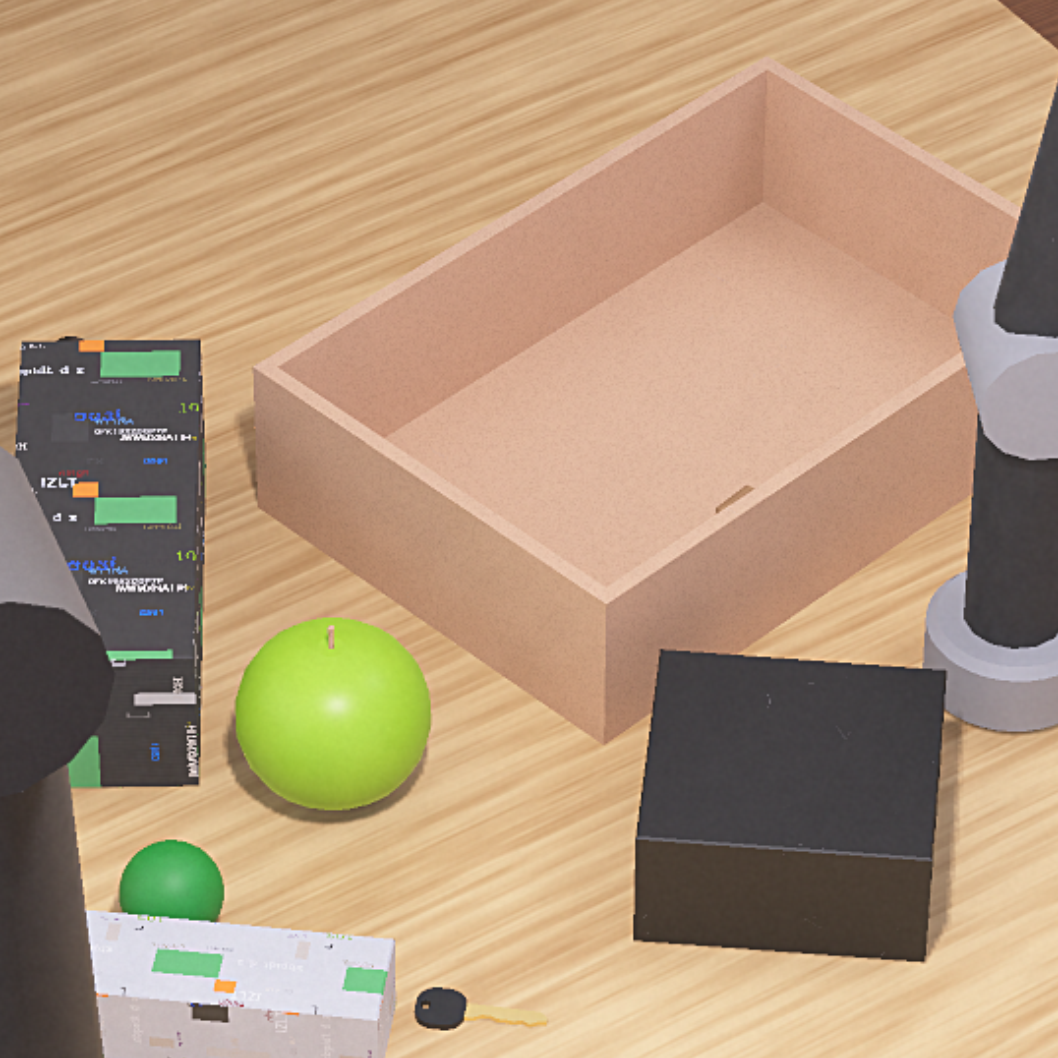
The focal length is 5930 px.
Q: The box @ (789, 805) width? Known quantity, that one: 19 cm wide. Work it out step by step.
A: Actual size ≈ 19.0 cm (your figure)
So the width is 19.0 cm.
